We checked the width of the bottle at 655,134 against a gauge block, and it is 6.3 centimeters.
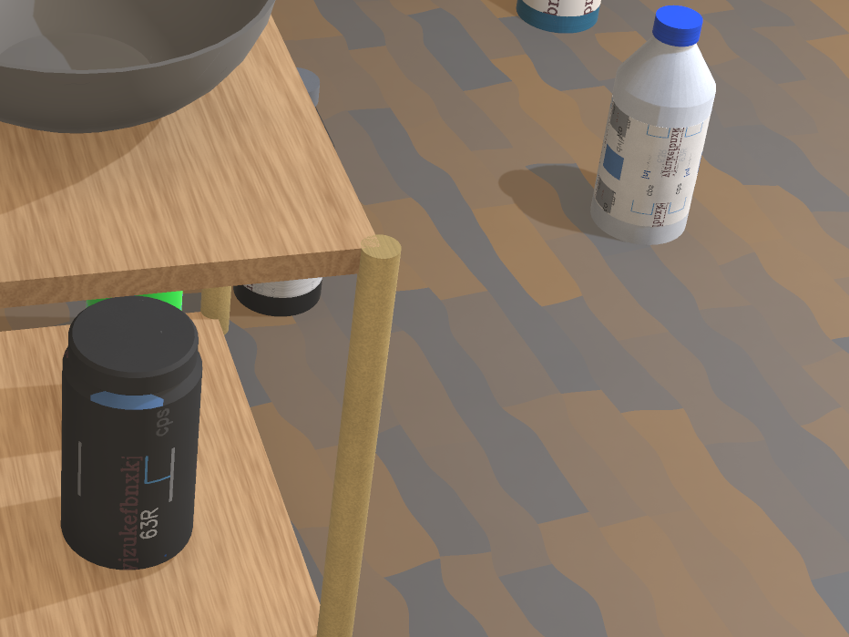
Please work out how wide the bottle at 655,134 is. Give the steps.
Physical size = 6.3 cm, as given
There's nothing to calculate: the width is 6.3 cm.
